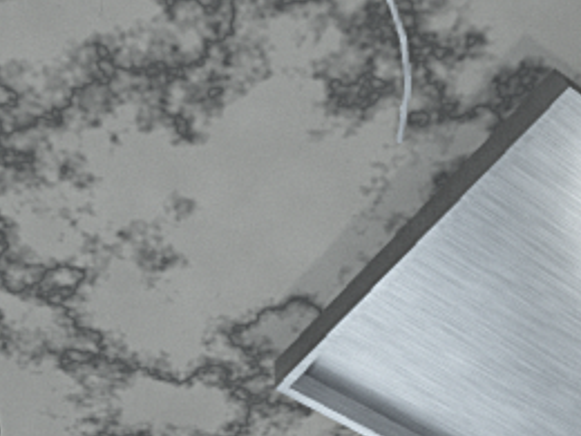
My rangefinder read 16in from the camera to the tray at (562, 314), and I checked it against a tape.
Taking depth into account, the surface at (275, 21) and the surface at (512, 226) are 5in apart.
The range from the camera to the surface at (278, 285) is 15in.
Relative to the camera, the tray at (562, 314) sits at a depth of 16in.
